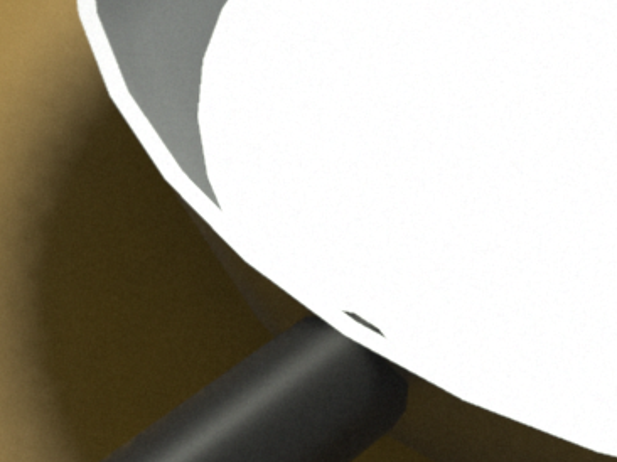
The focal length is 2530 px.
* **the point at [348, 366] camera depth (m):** 0.382
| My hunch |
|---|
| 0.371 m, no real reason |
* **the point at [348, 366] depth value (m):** 0.382
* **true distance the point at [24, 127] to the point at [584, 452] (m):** 0.143
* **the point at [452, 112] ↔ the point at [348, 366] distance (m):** 0.116
